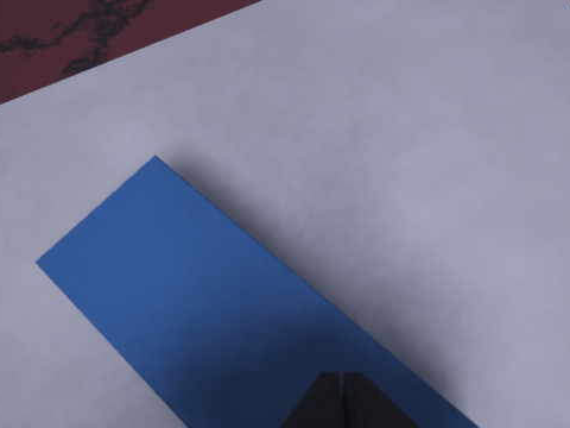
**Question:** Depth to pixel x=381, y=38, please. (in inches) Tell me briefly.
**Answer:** Around 11.9 inches.

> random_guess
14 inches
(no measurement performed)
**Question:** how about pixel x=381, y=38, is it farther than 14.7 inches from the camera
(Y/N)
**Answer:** N.

